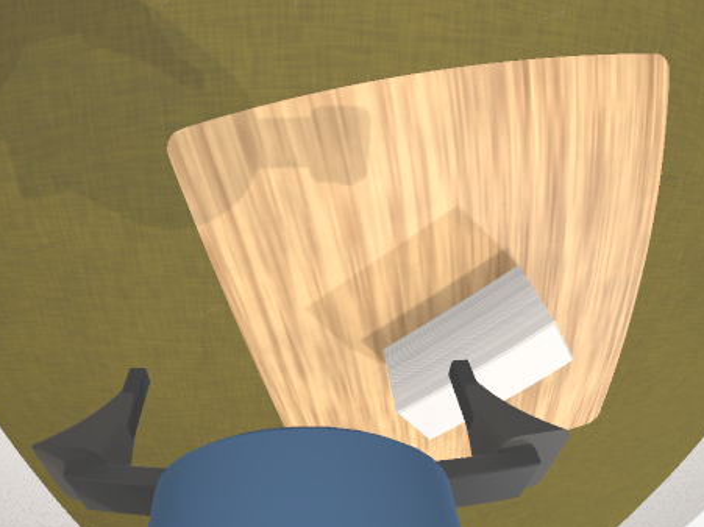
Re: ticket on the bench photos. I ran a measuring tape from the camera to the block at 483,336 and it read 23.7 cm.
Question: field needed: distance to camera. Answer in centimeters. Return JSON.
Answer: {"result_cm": 23.7}

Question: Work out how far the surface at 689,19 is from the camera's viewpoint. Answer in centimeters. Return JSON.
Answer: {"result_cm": 17.8}

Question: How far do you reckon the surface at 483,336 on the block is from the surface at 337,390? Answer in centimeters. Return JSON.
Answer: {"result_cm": 11.2}

